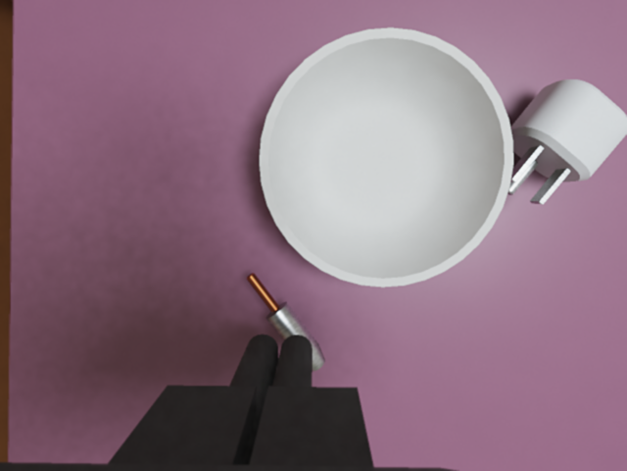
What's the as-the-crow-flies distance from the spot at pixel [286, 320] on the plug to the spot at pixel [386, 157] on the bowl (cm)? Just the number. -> 7.5
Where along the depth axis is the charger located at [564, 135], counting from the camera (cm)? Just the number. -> 12.8
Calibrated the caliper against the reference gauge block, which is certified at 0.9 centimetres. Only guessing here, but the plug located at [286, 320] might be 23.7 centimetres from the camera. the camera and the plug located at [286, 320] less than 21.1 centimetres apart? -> Yes.
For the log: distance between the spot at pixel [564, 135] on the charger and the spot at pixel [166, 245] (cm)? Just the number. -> 15.2
